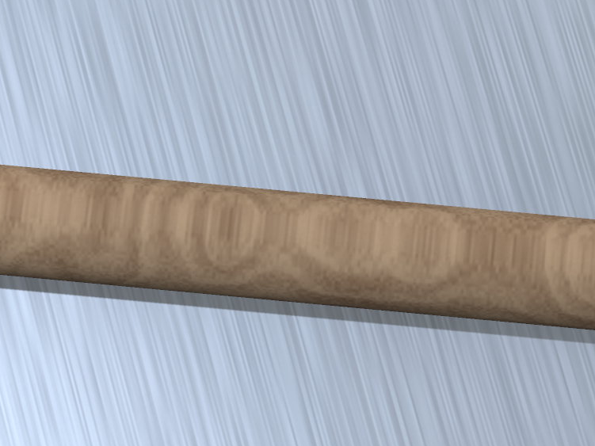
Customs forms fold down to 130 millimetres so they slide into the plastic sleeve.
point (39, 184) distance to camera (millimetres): 915
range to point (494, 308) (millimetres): 911
